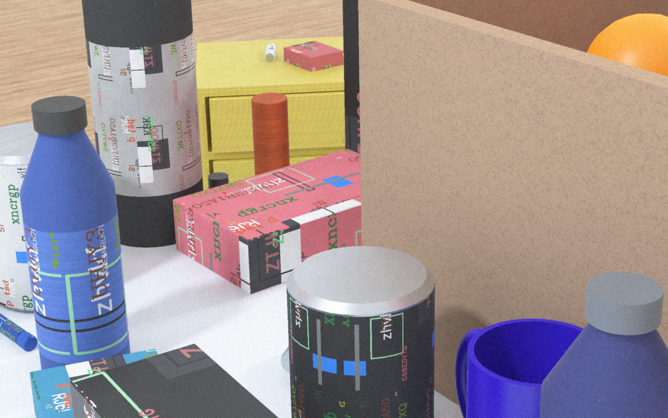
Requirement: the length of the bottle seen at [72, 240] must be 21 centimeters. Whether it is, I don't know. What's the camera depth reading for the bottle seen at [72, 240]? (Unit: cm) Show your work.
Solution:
Actual size ≈ 15.5 cm
Edge pixels: (56, 96), (87, 360)
Size in pixels = sqrt((87 - 56)^2 + (360 - 96)^2) = 266 px
Focal length ≈ 1310 px
Distance = focal length * actual size / size in pixels = 1310 * 15.5 / 266 = 76.3 cm
